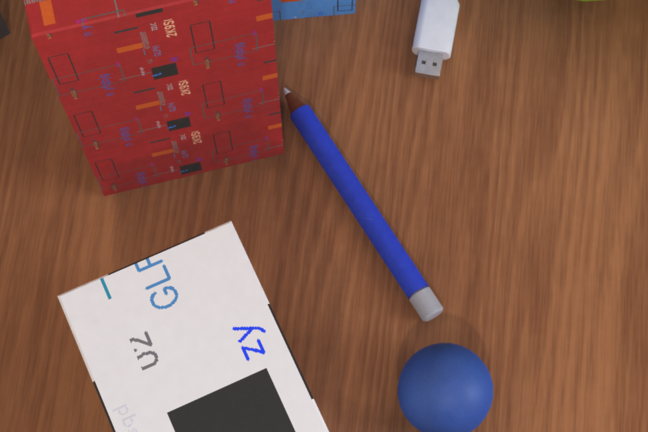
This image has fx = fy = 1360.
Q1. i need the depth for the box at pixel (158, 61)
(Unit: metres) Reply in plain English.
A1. I'd estimate 0.519m.

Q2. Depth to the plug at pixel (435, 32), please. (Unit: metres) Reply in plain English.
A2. Estimated at 0.651m.

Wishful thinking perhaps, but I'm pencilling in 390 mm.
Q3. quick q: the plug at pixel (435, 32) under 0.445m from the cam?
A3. No

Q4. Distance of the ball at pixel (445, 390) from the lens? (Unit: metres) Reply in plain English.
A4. Estimated at 0.564m.

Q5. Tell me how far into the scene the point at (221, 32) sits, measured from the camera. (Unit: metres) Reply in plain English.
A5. Around 0.51m.

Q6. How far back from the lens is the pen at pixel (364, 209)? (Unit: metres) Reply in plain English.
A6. It's 0.621m away.

